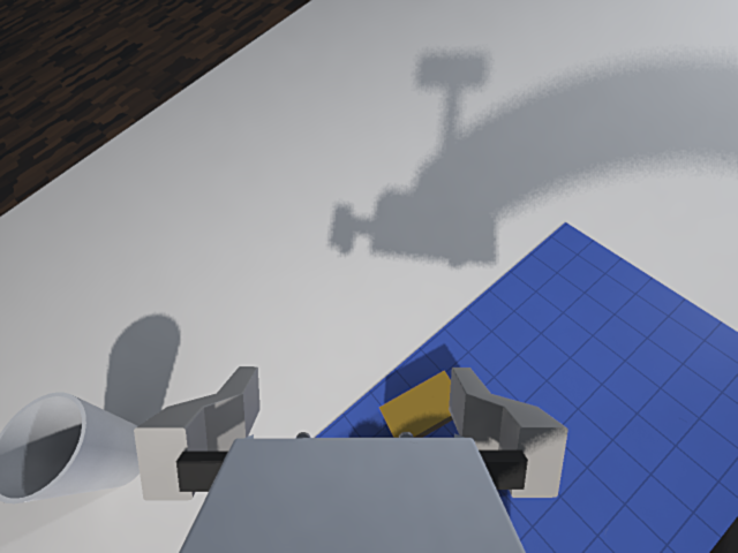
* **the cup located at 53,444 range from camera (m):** 0.298
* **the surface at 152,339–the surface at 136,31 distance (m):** 2.606
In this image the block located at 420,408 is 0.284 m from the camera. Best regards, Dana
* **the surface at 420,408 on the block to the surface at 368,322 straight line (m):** 0.101
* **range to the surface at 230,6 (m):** 2.162
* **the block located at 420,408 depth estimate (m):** 0.284
